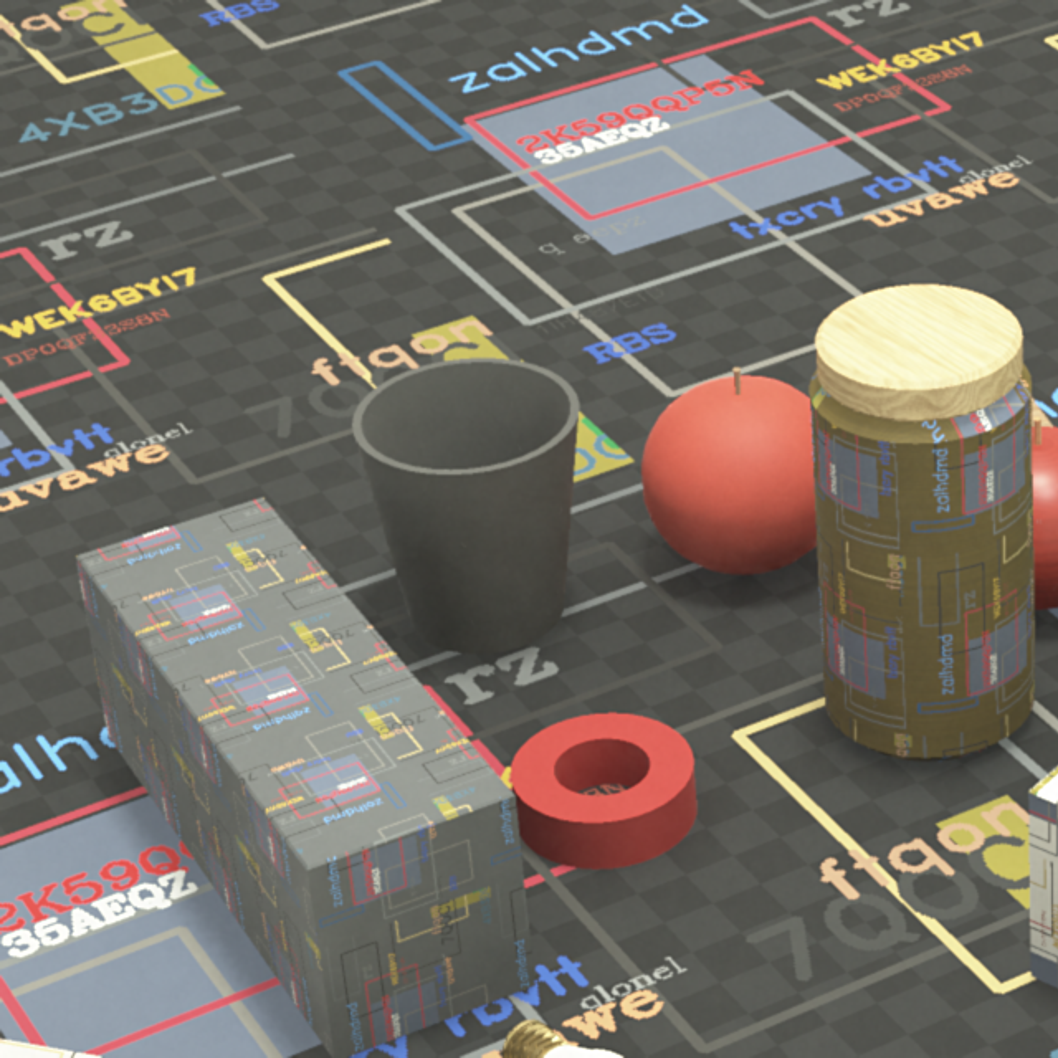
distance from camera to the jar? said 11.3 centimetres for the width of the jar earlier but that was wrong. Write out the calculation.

True size ≈ 7.0 cm
Endpoints: (817, 526), (1031, 520)
Apparent size = √((1031 - 817)² + (526 - 520)²) = 214 px
Focal length ≈ 3630 px
Distance = focal length × true size / apparent size = 3630 × 7.0 / 214 = 118.7 cm
